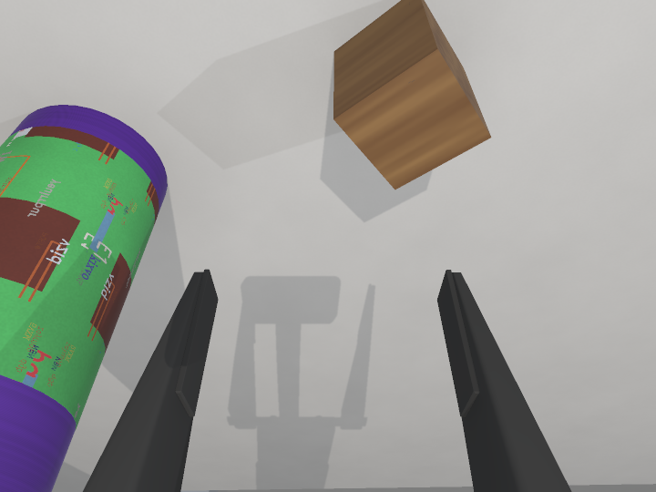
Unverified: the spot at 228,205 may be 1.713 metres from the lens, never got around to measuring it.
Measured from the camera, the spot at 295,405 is 0.385 metres away.
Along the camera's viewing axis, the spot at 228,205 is 0.216 metres out.
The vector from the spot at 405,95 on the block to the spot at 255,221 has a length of 0.118 metres.
